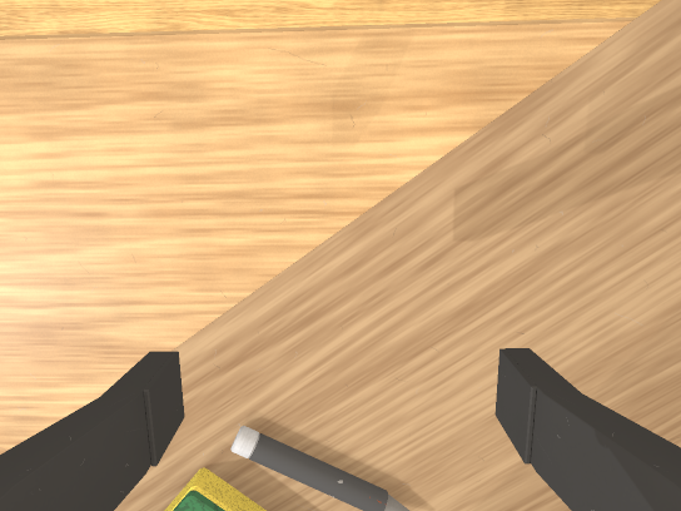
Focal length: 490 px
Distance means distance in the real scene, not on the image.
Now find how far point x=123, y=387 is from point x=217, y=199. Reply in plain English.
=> Estimated: 124 millimetres.
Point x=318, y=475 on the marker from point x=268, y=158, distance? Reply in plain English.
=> Estimated: 159 millimetres.
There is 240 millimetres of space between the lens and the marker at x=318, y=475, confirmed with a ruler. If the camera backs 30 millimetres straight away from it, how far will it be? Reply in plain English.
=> That would be 270 millimetres.
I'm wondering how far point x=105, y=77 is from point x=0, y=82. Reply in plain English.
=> Straight line: 48 millimetres.
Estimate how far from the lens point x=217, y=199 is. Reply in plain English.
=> It's 224 millimetres away.
